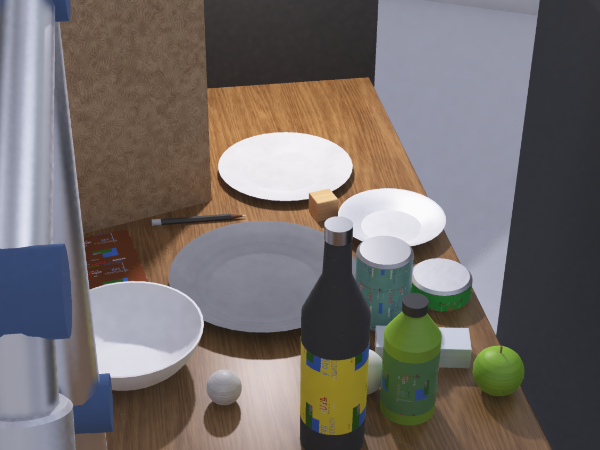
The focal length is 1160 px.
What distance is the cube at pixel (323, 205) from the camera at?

1.738 m

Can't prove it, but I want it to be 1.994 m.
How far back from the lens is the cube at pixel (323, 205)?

1.738 m

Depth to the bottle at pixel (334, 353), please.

1.249 m

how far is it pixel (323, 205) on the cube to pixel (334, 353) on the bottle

0.517 m

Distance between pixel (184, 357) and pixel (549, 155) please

1.026 m

